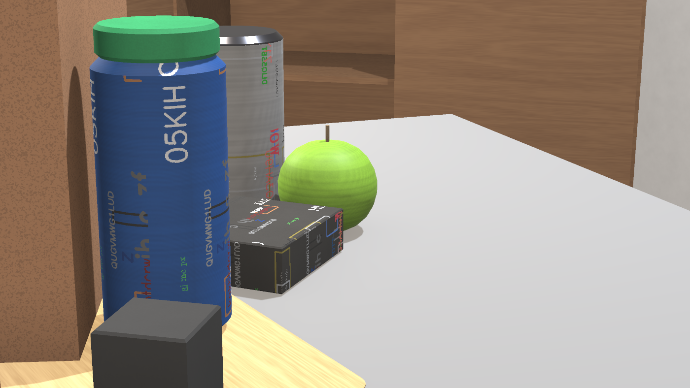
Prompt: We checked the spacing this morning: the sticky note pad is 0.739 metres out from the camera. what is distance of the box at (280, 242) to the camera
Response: It's about 0.601 metres away.

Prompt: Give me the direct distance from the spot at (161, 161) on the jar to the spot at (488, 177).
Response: Around 0.39 metres, point to point.

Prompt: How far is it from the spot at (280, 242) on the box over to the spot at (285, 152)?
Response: It's about 0.327 metres.

